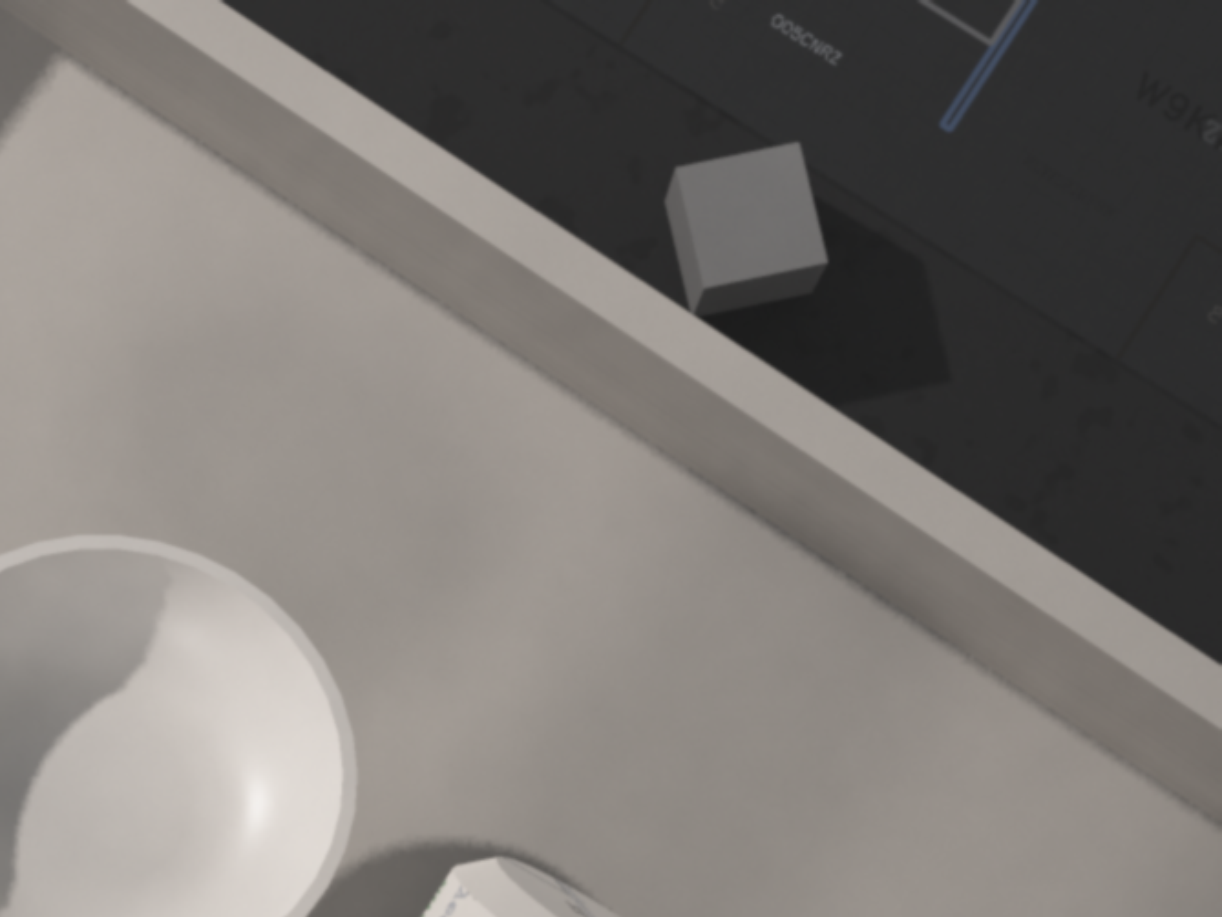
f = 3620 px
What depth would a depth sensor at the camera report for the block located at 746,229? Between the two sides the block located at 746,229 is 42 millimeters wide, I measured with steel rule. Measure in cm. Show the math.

Actual size ≈ 4.2 cm, as given
Endpoints: (676, 244), (815, 215)
Apparent size = sqrt((815 - 676)^2 + (244 - 215)^2) = 142 px
Depth = focal length * actual size / apparent size = 3620 * 4.2 / 142 = 107.1 cm
